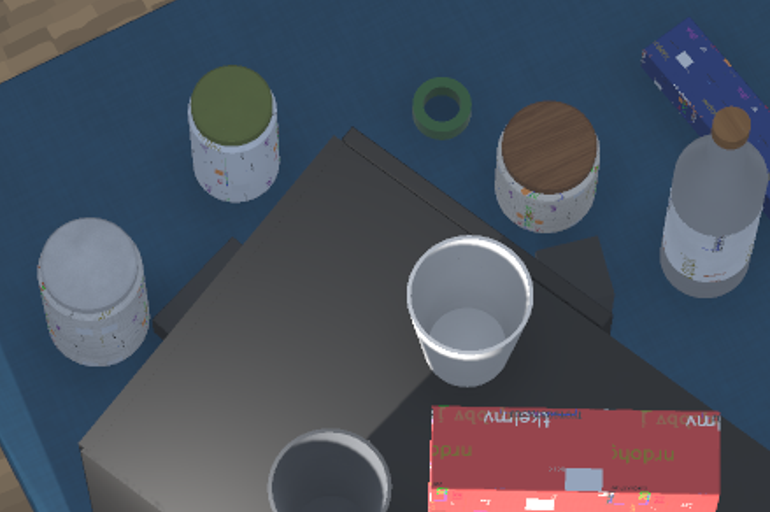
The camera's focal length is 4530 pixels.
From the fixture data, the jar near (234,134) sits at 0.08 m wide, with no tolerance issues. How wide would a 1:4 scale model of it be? 0.02 m
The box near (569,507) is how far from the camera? 3.39 m
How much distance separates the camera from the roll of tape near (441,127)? 4.32 m
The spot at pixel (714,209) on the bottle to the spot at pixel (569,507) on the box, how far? 0.77 m
